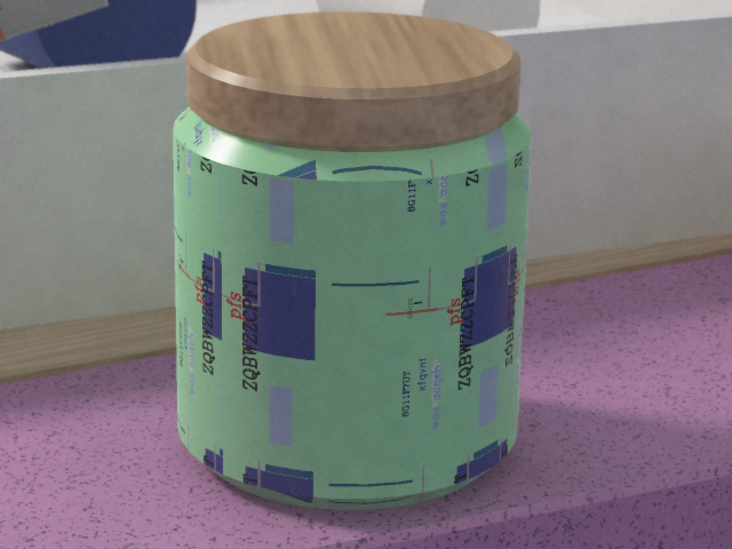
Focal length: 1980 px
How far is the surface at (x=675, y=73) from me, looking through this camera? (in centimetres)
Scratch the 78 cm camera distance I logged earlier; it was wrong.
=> 64.2 centimetres
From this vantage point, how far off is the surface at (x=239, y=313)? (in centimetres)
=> 46.4 centimetres
